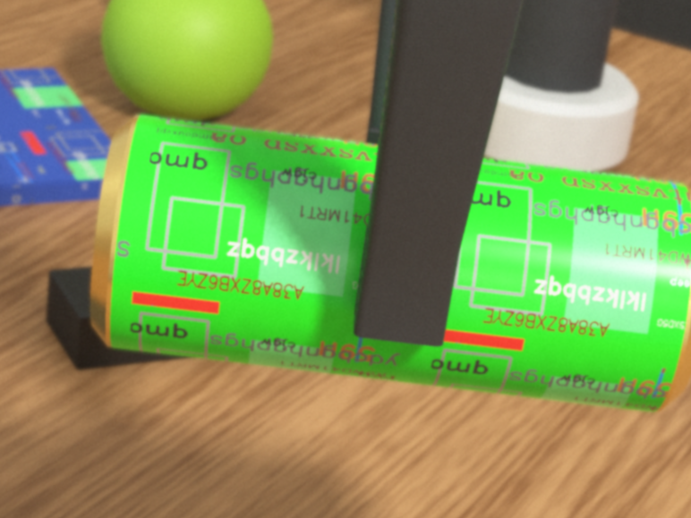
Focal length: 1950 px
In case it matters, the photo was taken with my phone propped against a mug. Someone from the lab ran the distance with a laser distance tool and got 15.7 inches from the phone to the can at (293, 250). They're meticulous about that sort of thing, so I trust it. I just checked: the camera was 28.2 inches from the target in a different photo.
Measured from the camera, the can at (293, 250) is 15.7 inches away.
